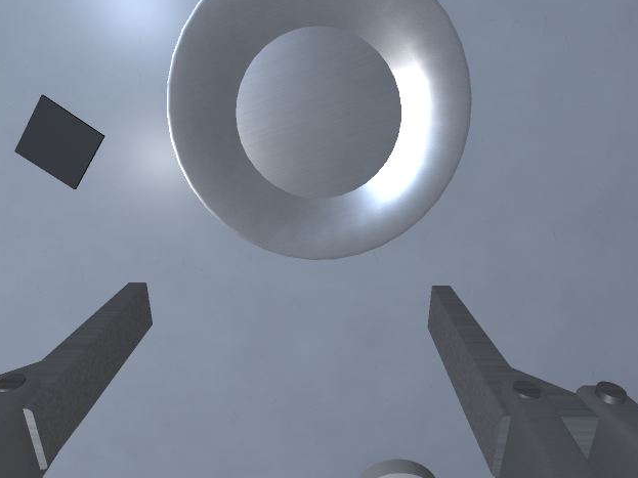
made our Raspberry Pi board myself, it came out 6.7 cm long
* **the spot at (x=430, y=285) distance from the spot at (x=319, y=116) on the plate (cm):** 17.3
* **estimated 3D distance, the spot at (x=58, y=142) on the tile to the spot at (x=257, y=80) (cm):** 16.6
